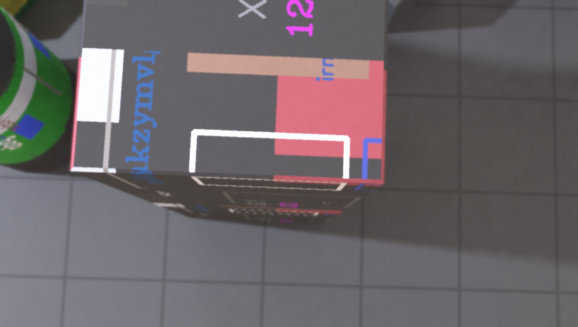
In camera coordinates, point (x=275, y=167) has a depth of 16 centimeters.
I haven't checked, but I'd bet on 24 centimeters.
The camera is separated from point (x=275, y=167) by 16 centimeters.
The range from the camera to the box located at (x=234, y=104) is 16 centimeters.
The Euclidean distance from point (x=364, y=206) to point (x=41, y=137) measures 16 centimeters.
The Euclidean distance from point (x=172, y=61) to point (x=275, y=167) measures 3 centimeters.
